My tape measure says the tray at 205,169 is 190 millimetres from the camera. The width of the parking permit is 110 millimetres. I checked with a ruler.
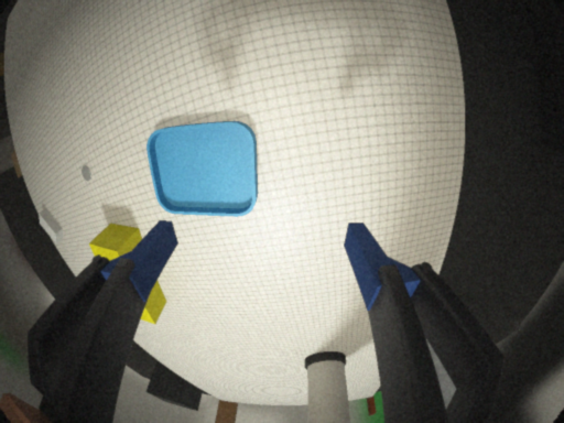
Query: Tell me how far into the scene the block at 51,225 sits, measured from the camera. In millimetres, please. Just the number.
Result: 232
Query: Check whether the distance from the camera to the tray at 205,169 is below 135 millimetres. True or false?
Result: false
